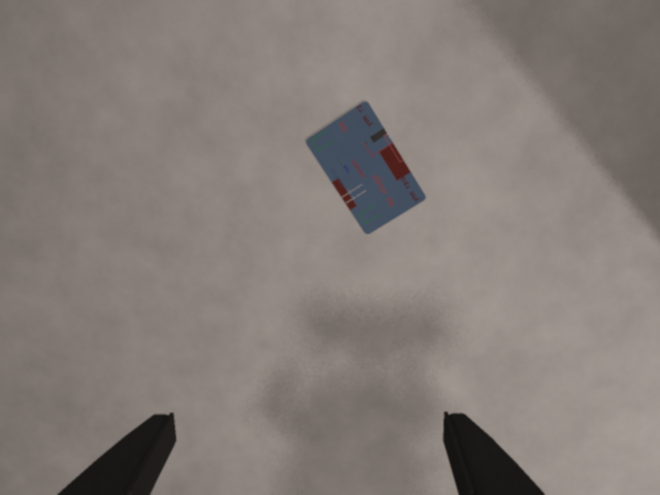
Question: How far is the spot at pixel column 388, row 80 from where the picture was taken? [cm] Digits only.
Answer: 39.6

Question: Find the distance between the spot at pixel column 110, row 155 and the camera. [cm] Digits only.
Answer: 41.8

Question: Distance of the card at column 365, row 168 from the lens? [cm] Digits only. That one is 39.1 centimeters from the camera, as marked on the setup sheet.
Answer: 39.1

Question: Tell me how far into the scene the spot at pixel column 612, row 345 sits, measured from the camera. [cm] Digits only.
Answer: 42.4

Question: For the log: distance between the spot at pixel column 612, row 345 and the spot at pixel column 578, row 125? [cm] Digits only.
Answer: 17.1

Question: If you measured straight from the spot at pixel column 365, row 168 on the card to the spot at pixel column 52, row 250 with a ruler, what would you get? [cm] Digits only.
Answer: 24.2

